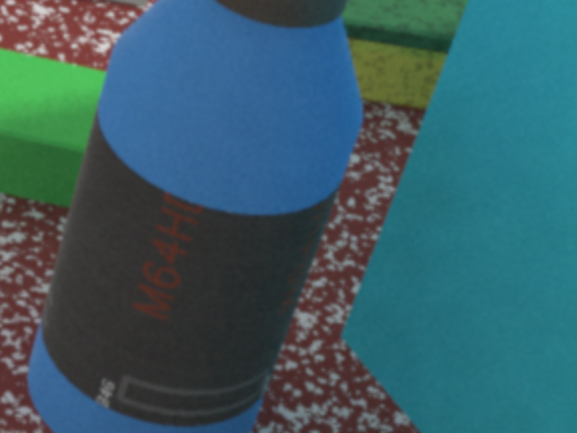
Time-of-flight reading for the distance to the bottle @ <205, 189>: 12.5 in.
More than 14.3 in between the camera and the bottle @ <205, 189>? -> no
